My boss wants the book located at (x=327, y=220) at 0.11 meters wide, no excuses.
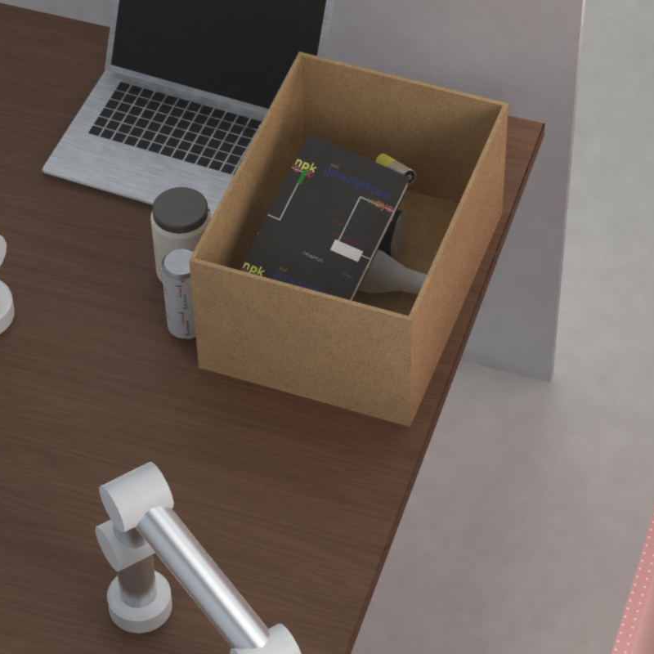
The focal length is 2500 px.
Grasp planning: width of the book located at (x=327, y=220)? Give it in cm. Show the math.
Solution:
Distance ~ 330.7 cm
Edges: (275, 199), (377, 248)
Size in the image = sqrt((377 - 275)**2 + (248 - 199)**2) = 113 px
Actual size = distance * size in the image / focal length = 330.7 * 113 / 2500 = 14.9 cm
